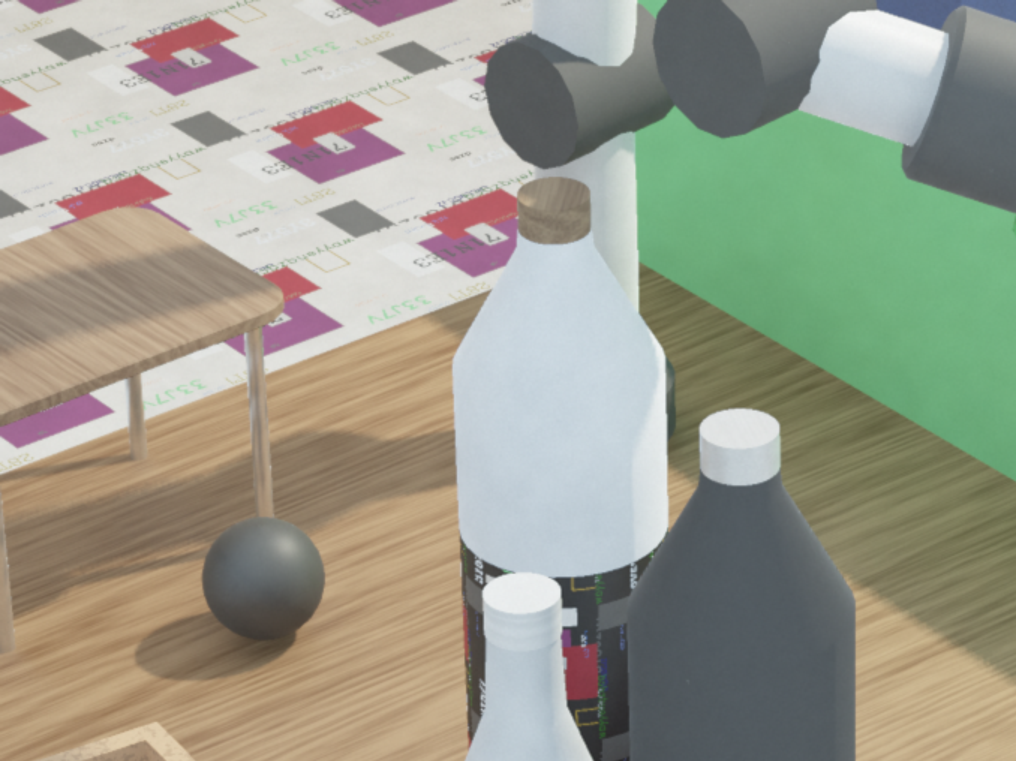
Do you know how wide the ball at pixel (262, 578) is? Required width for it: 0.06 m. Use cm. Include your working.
Depth ≈ 243.0 cm
Endpoints: (203, 578), (324, 578)
Size in the image = 324 − 203 = 121 px
Focal length ≈ 5300 px
Physical size = depth × size in the image ÷ focal length = 243.0 × 121 ÷ 5300 = 5.5 cm
